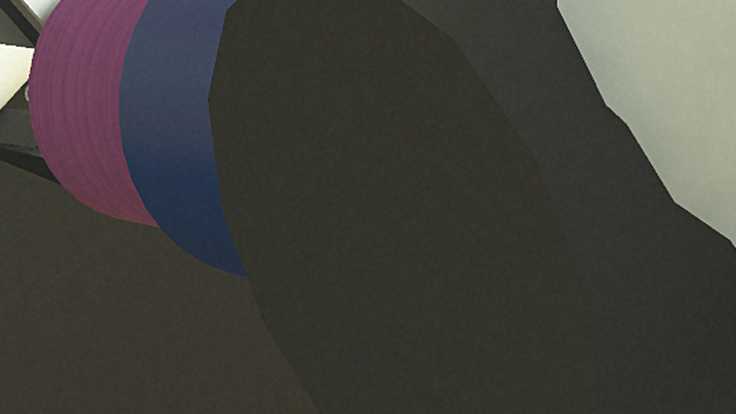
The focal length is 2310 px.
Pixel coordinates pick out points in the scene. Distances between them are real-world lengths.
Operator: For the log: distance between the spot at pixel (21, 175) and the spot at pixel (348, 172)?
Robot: They're about 0.513 meters apart.
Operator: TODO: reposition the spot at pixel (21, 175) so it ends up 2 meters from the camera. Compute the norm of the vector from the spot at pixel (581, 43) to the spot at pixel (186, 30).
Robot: Roughly 0.127 meters in a straight line.
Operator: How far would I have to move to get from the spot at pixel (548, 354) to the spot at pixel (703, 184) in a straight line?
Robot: 0.032 meters
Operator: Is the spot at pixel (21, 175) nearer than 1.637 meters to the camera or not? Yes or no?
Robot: yes
